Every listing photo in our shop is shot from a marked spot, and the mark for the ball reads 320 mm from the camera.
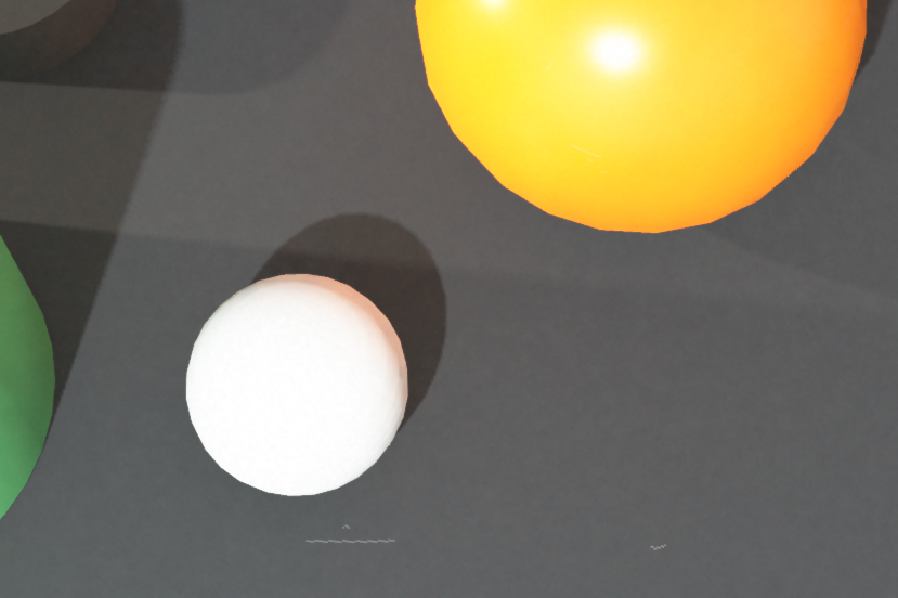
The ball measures 28 mm across.
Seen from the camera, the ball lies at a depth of 320 mm.
